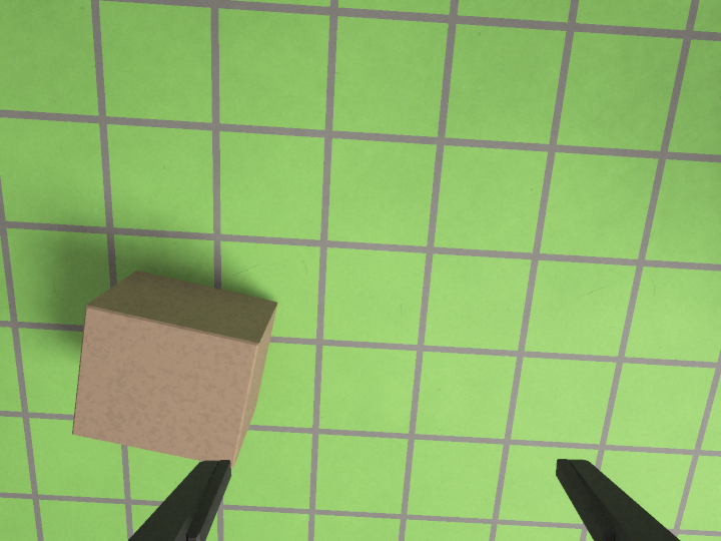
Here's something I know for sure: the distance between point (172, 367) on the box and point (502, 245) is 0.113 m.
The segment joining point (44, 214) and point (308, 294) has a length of 0.093 m.
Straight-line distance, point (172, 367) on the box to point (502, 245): 0.113 m.
